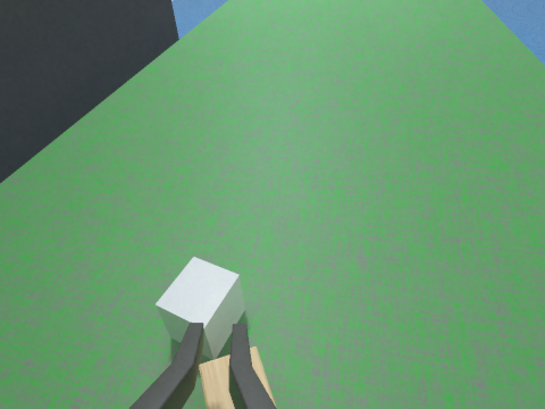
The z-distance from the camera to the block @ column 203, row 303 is 17.3 cm.
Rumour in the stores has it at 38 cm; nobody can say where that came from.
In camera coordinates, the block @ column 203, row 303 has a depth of 17.3 cm.
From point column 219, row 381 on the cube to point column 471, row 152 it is 29.3 cm.
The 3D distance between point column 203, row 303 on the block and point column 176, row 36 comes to 110.6 cm.
